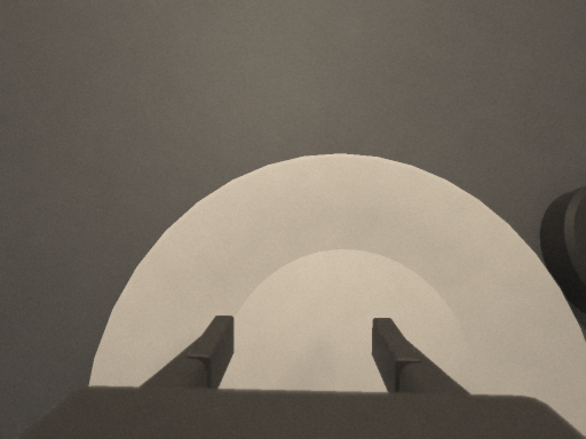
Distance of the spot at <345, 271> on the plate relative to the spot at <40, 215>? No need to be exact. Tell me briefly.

17 cm or so.

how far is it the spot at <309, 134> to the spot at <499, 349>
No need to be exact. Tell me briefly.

approx 17 cm

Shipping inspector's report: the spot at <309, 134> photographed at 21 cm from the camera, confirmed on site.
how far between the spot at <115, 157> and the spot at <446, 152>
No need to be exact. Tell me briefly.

Straight line: 22 cm.

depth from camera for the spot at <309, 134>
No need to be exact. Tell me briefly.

It's 21 cm, as stated.

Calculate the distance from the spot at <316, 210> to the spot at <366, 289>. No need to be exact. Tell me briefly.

5 cm

